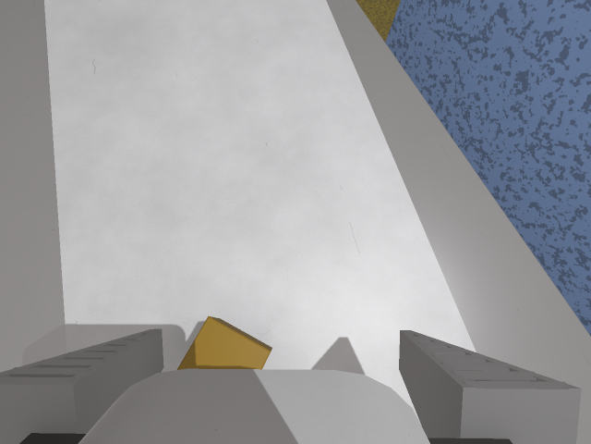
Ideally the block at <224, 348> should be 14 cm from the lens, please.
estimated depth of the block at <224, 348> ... 16 cm
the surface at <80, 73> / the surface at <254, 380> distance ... 28 cm
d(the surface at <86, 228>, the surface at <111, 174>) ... 4 cm
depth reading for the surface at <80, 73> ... 25 cm
